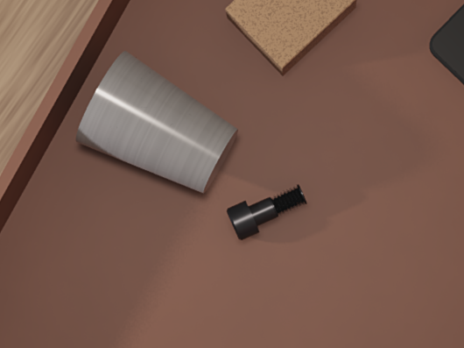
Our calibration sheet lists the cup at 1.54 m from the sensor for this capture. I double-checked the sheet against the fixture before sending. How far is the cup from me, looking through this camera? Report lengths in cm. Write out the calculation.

Depth = 154.0 cm (from the question)
There's nothing to calculate: the depth is 154.0 cm.
